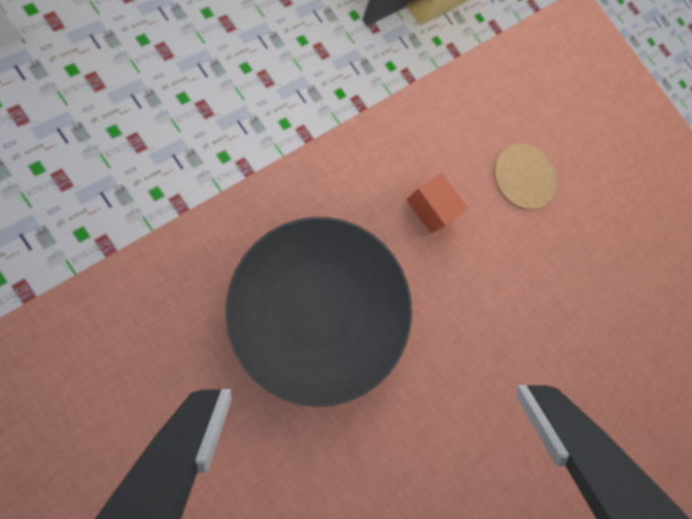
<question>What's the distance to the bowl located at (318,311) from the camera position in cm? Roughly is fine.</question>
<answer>43 cm</answer>
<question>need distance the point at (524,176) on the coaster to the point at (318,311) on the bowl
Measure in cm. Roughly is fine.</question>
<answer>32 cm</answer>
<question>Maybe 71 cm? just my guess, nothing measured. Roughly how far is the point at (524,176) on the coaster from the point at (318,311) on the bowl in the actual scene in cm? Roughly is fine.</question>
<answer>32 cm</answer>
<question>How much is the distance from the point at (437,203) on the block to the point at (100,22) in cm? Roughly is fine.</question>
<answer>155 cm</answer>
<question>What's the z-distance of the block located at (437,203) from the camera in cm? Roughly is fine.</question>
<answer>44 cm</answer>
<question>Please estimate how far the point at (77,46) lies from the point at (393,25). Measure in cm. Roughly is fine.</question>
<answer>118 cm</answer>
